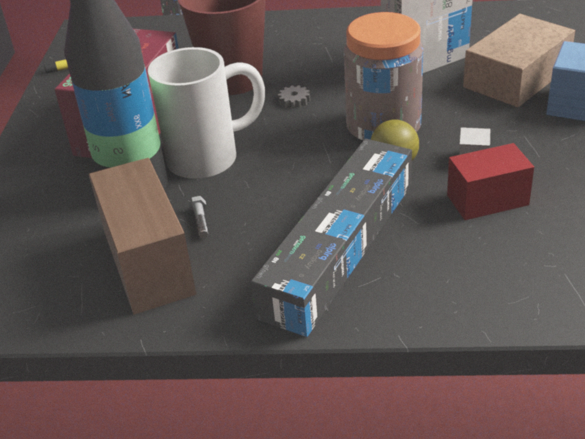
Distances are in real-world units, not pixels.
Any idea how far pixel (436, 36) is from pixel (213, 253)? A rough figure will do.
0.35m.

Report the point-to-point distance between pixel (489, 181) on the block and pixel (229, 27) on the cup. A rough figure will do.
0.3m.

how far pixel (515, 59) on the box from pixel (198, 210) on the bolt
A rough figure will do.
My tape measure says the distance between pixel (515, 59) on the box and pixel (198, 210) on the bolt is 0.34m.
0.34m.

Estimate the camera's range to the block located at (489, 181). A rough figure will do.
0.68m.

